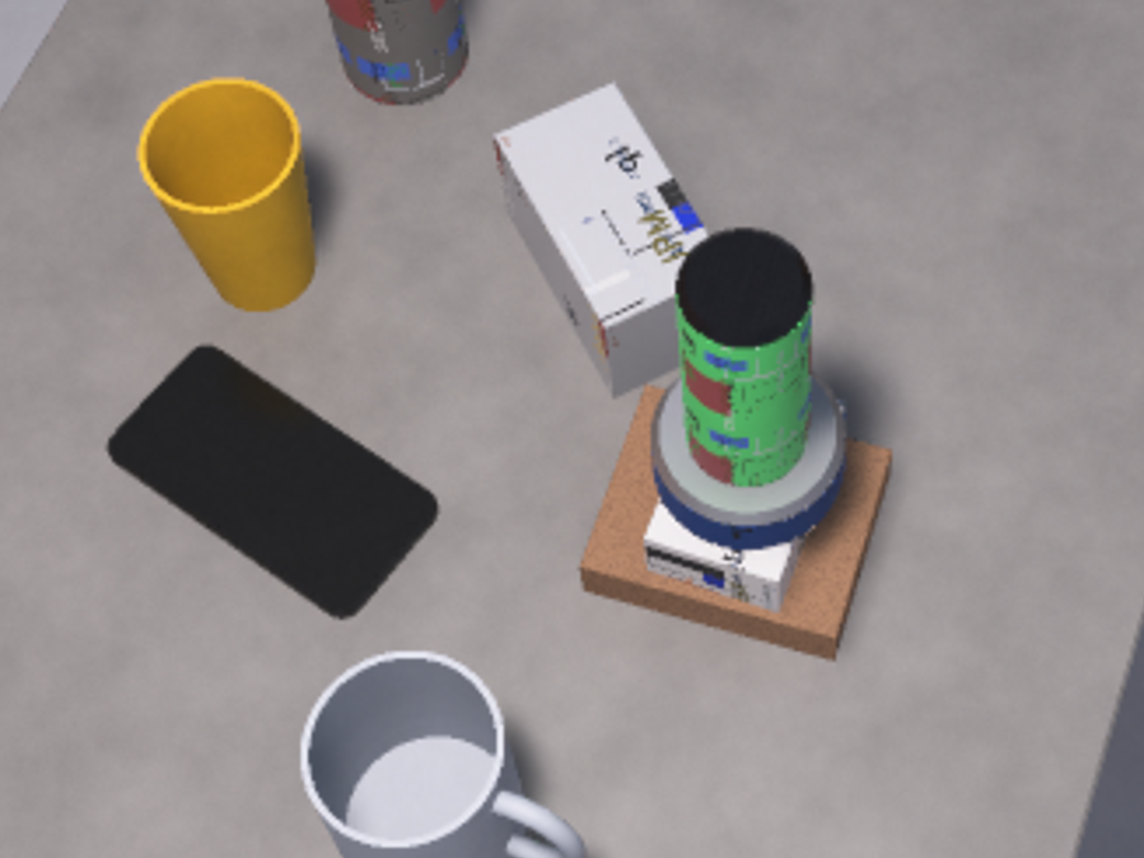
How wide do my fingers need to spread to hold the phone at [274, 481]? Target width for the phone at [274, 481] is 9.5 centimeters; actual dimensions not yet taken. 7.4 centimeters
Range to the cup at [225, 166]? 116.4 centimeters
